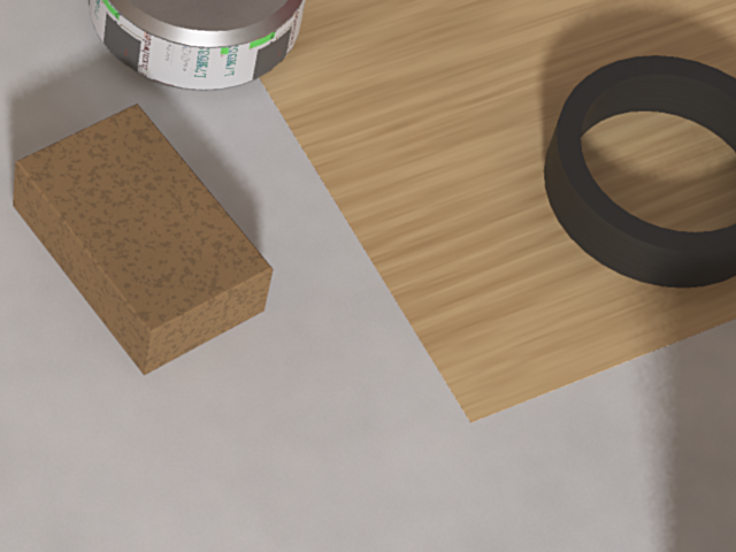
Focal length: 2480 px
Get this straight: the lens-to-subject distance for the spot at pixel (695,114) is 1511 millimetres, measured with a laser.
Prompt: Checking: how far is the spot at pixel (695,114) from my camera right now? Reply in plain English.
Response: The depth is 1511 millimetres.

